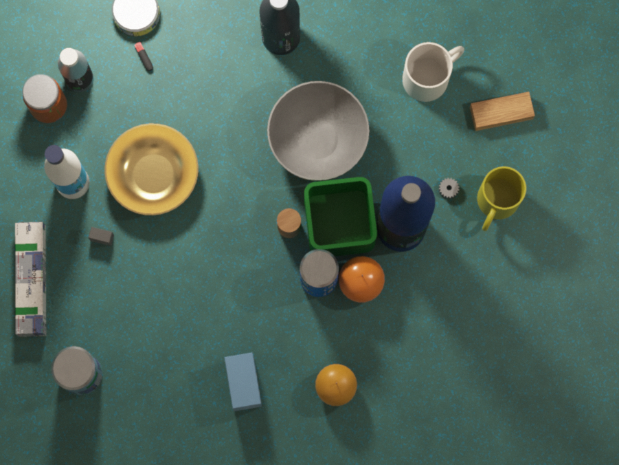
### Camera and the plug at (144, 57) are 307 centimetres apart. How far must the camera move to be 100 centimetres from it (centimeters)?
207

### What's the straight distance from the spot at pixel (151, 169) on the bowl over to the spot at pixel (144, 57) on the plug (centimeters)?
21

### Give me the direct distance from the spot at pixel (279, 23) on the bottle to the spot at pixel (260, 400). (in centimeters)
65

